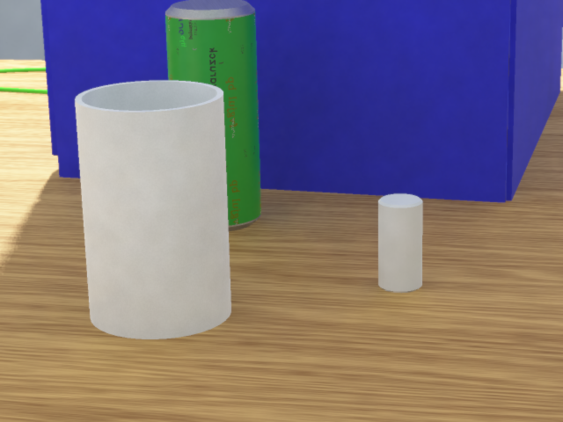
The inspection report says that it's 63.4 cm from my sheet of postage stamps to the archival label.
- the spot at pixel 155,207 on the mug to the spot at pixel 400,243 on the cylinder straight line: 13.8 cm
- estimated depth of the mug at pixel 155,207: 65 cm
